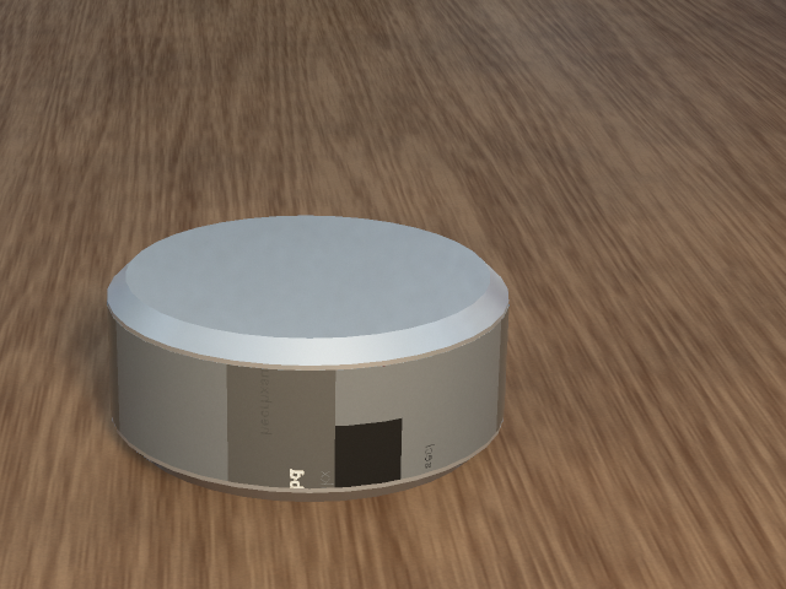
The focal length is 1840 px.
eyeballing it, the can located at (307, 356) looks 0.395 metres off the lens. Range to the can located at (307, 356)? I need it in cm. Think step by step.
Real size ~ 8.2 cm
Endpoints: (109, 358), (506, 358)
Apparent size = 506 - 109 = 397 px
Depth = focal length * real size / apparent size = 1840 * 8.2 / 397 = 38.0 cm
